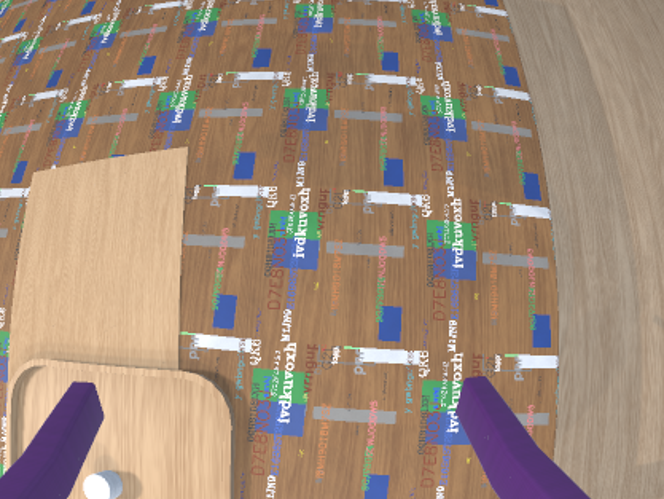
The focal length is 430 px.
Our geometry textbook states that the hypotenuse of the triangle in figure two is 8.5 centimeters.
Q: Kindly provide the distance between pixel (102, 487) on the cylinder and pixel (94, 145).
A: Approximately 40 centimeters.
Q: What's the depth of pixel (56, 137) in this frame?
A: About 48 centimeters from the camera.
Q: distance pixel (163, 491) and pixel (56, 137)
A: About 46 centimeters apart.
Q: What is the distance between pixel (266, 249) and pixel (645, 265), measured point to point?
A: ~127 centimeters
